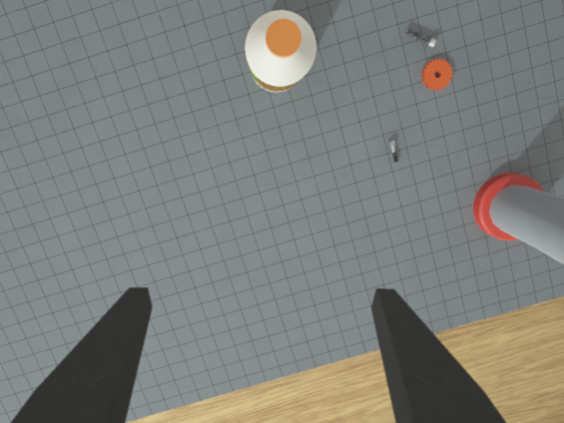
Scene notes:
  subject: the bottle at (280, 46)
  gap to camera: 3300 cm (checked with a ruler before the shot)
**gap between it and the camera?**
It looks closer to 35.6 cm, so I'd double-check that 3300 cm.

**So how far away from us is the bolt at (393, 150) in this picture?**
56.4 cm

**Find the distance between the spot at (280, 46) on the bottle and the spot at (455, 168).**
33.5 cm

